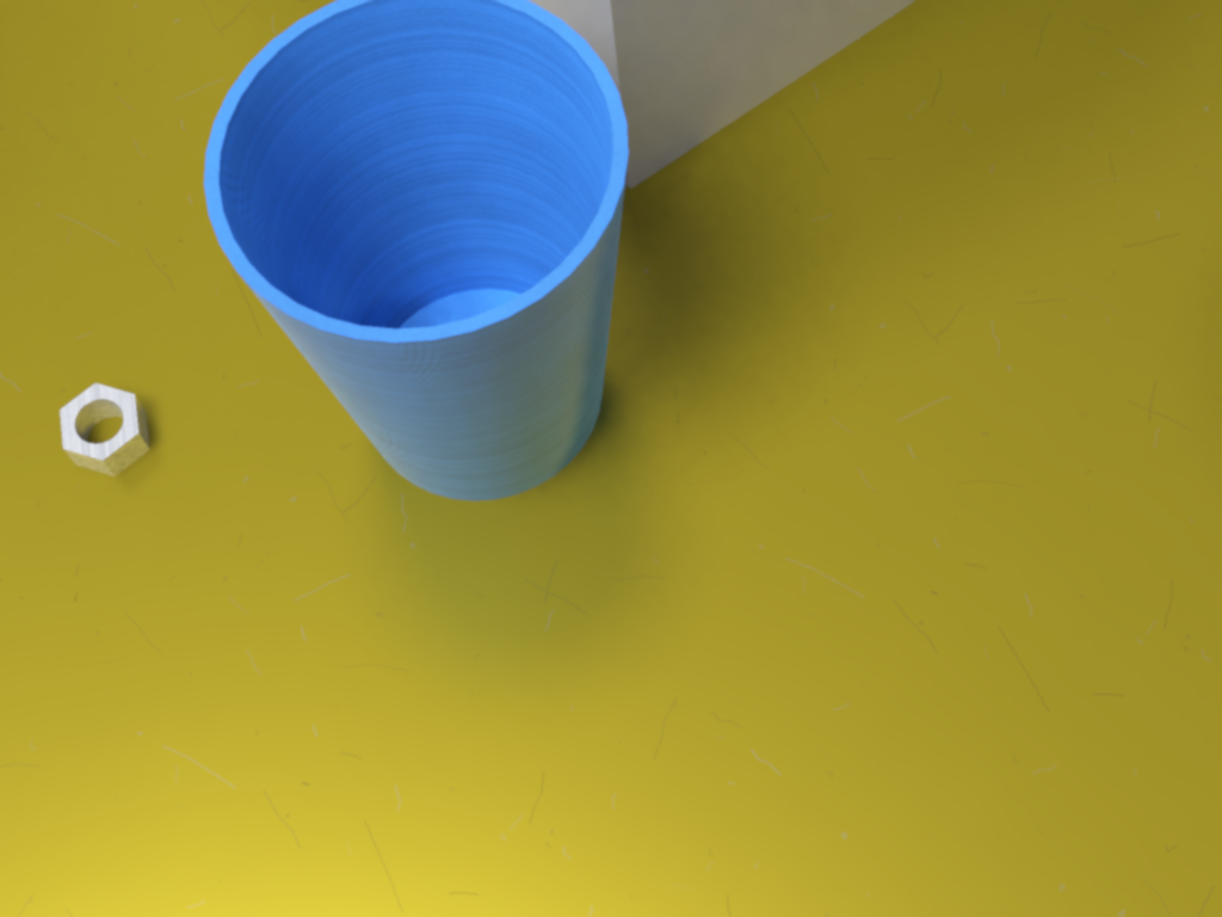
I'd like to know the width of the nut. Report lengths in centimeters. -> 2.2 cm.
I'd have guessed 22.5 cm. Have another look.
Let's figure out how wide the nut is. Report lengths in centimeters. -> 2.2 cm.
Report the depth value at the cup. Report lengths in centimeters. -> 47.6 cm.
